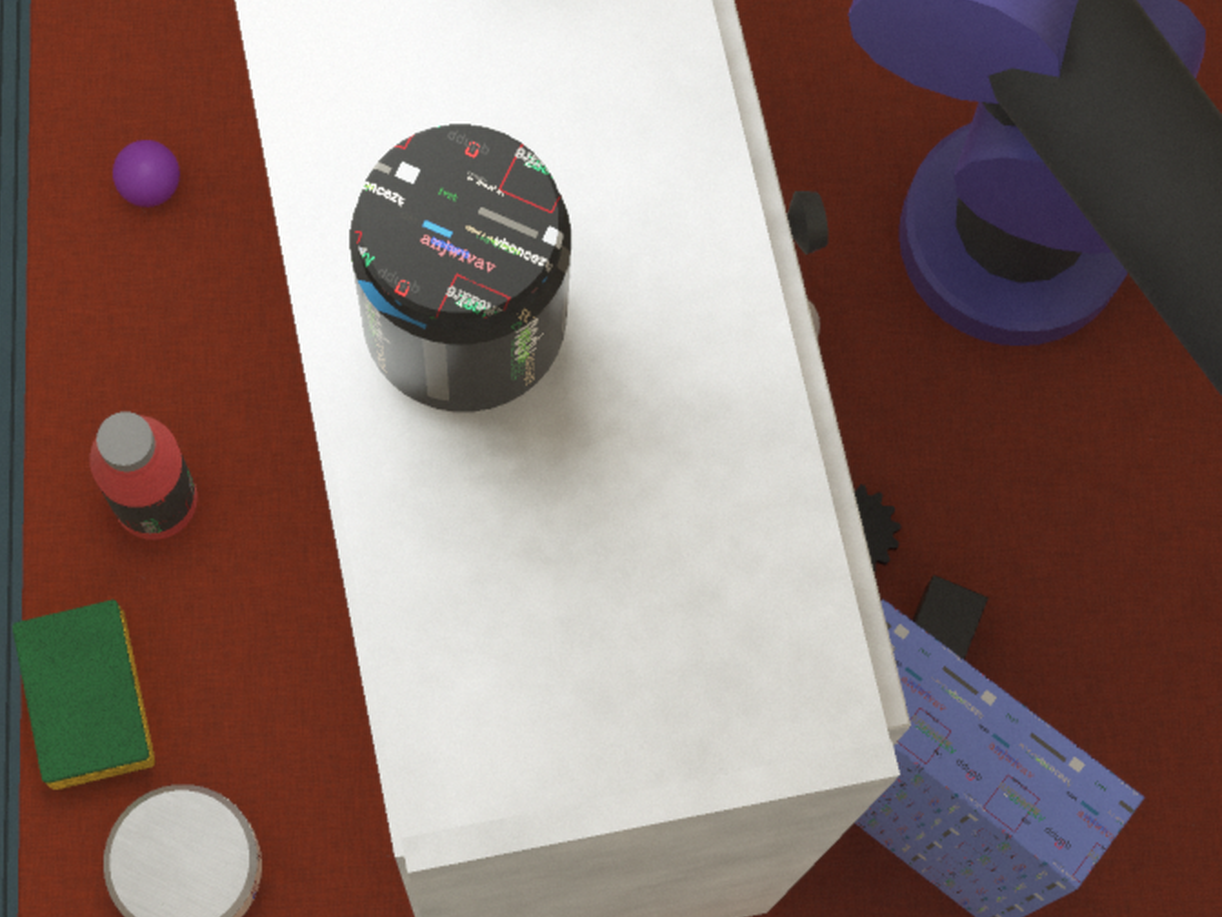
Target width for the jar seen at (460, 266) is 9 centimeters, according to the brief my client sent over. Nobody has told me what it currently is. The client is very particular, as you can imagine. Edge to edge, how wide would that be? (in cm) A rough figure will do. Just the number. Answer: 8
